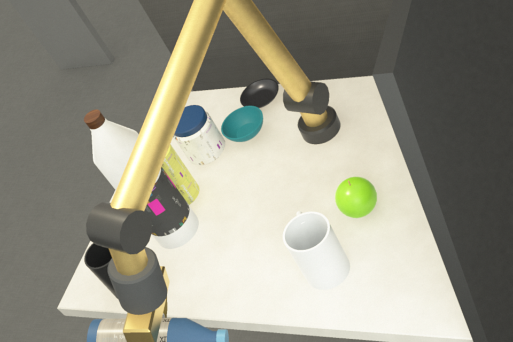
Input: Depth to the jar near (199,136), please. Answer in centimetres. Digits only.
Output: 148.2
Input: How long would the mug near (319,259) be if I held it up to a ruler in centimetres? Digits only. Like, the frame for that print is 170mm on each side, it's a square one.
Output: 12.9
